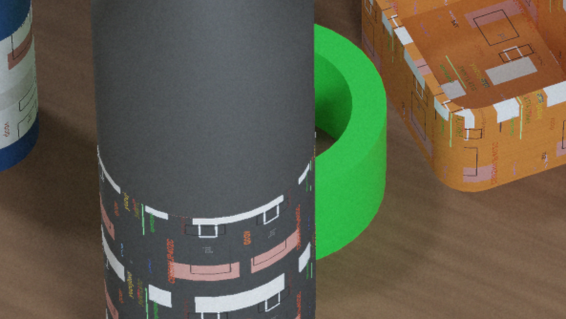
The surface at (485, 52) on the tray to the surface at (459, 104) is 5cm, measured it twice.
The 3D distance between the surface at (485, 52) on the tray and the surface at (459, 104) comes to 5cm.
